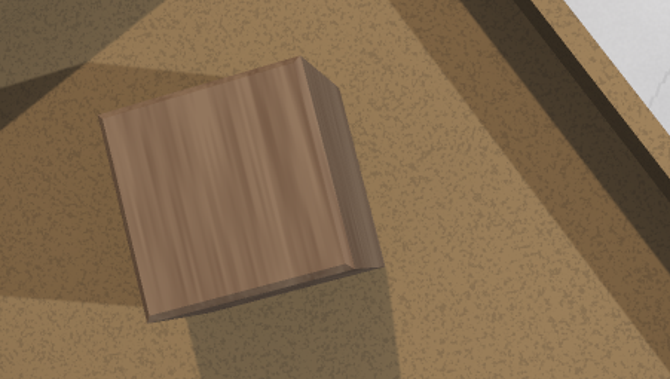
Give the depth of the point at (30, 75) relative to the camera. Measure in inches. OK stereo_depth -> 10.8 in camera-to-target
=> 10.8 in from the camera.
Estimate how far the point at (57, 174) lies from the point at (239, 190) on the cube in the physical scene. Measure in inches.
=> I get 3 in.
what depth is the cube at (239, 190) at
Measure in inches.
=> 8.5 in from the camera.
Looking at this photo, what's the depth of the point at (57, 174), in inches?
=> 10.7 in.
